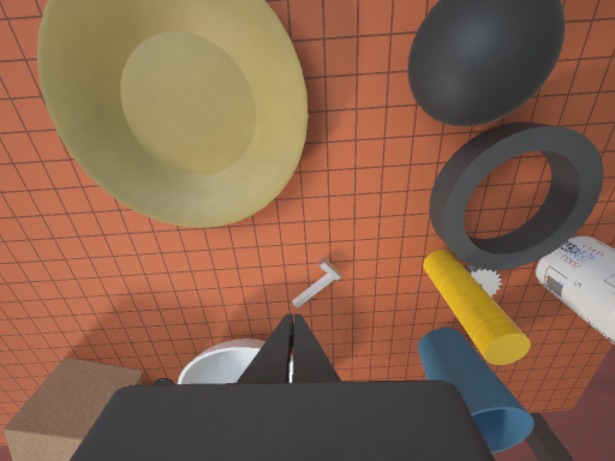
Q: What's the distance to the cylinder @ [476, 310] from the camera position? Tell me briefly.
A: Estimated at 17.7 centimetres.
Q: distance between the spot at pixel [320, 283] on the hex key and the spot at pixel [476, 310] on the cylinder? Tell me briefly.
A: About 11.4 centimetres, straight-line.
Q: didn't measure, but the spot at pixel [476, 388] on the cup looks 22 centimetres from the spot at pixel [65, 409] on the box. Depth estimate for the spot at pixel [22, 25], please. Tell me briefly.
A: 16 centimetres from the camera.
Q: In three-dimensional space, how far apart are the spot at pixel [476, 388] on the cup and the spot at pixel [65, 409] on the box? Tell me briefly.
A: Roughly 34.2 centimetres.
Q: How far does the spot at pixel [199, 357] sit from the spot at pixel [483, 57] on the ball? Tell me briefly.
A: They're about 27.1 centimetres apart.
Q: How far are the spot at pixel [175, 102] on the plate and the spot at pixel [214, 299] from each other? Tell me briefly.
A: ~16.2 centimetres
